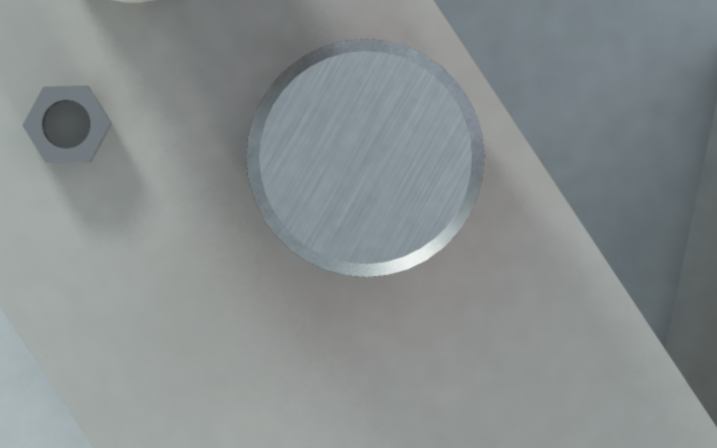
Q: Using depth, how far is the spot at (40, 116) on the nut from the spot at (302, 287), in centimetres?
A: roughly 10.6 cm
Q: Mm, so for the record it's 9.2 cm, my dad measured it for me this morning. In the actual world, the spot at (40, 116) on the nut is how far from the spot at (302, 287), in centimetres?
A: 9.2 cm
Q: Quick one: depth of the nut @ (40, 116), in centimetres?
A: roughly 107.4 cm
